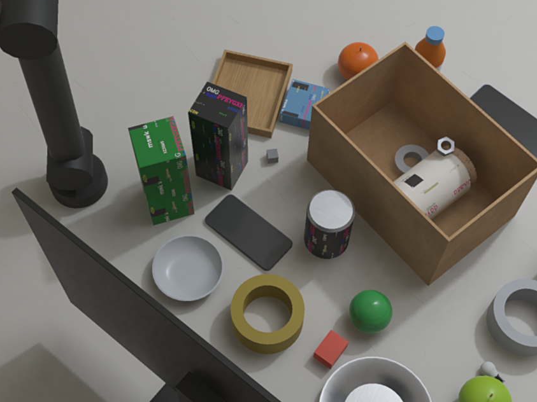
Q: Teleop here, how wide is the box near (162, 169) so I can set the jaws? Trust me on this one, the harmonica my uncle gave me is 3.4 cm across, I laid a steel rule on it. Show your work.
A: Distance: about 127.9 cm
Opposite edges: (140, 176), (186, 164)
Size in pixels = sqrt((186 - 140)^2 + (176 - 164)^2) = 48 px
Focal length: about 850 px
Actual size = distance * size in pixels / focal length = 127.9 * 48 / 850 = 7.2 cm
